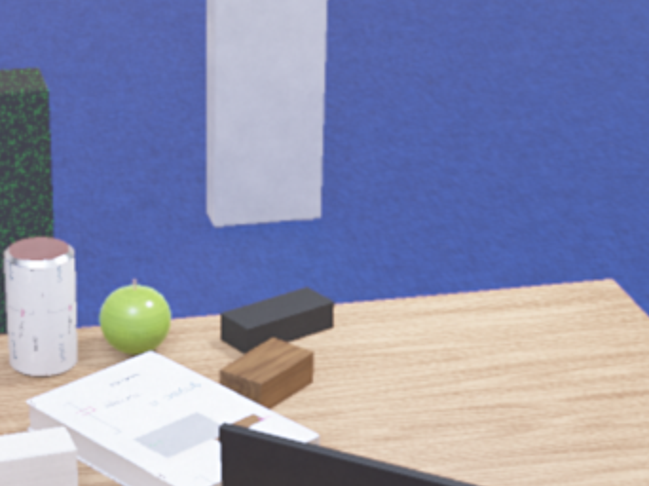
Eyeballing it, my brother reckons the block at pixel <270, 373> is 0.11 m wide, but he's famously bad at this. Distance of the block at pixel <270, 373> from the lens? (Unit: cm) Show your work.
Real size ~ 5.7 cm
Edges: (256, 350), (286, 400)
Size in pixels = sqrt((286 - 256)**2 + (400 - 350)**2) = 58 px
Focal length ~ 1940 px
Distance from the camera = focal length * real size / size in pixels = 1940 * 5.7 / 58 = 190.7 cm
